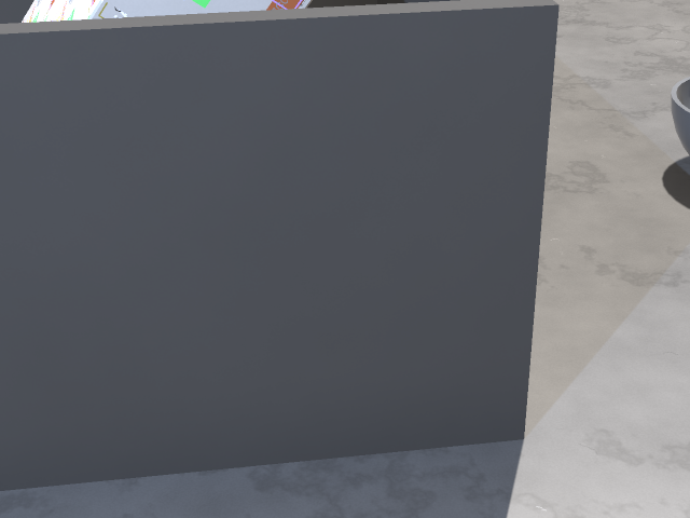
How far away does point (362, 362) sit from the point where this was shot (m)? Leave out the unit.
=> 0.361
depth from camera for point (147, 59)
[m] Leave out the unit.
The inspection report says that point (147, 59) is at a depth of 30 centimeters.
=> 0.3
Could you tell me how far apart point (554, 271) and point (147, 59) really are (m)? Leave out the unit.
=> 0.276
